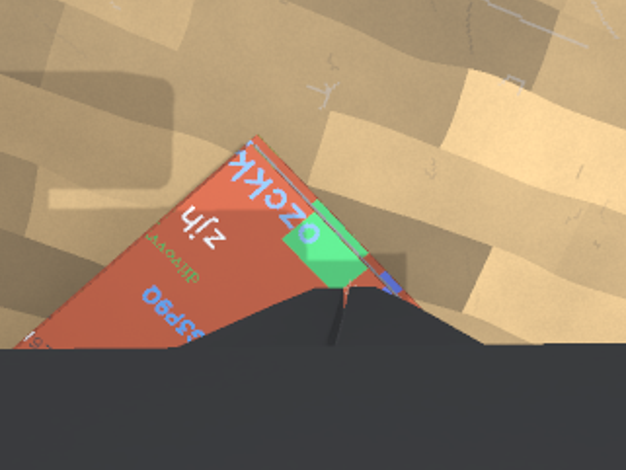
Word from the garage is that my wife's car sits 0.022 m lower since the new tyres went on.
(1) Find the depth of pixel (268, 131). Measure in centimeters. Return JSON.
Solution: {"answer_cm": 18.9}
